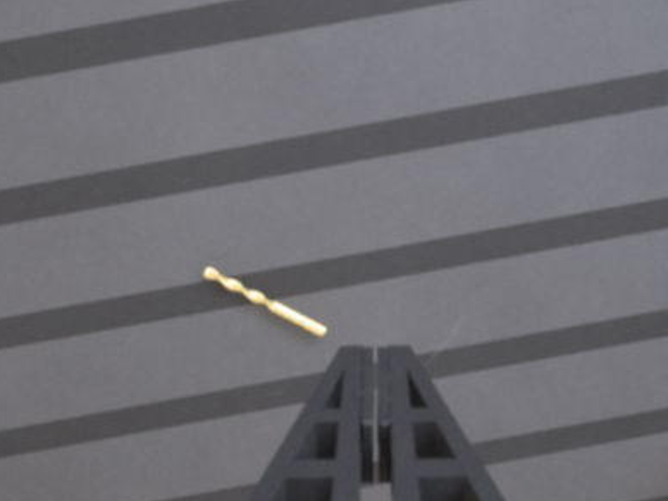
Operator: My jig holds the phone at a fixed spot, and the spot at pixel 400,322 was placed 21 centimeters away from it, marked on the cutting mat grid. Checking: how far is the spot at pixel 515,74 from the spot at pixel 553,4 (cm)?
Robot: 2.6 centimetres
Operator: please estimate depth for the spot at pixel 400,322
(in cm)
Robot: 21 centimetres
